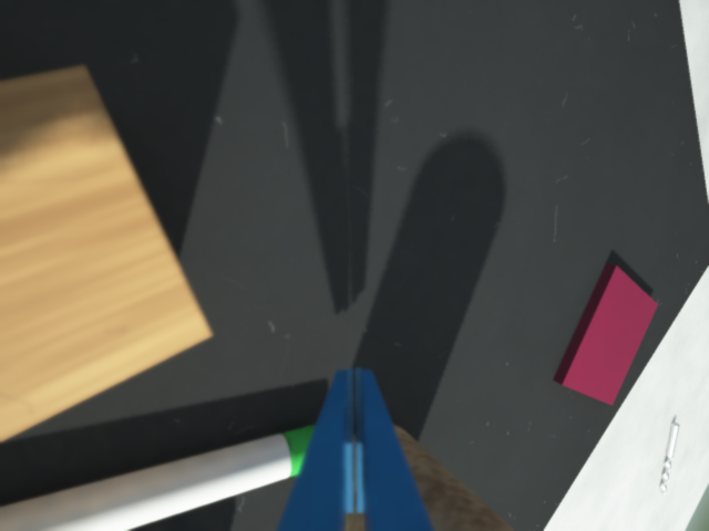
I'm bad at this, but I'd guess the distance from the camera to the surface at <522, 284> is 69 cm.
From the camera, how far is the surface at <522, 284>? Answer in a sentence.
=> In camera coordinates, the surface at <522, 284> has a depth of 16.2 cm.
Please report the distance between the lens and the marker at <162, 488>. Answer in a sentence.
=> The distance between the lens and the marker at <162, 488> is 9.2 cm.
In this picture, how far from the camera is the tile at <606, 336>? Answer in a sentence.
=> Measured from the camera, the tile at <606, 336> is 20 cm away.
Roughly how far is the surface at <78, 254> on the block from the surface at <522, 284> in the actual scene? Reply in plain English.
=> Straight-line distance, the surface at <78, 254> on the block to the surface at <522, 284>: 15.2 cm.
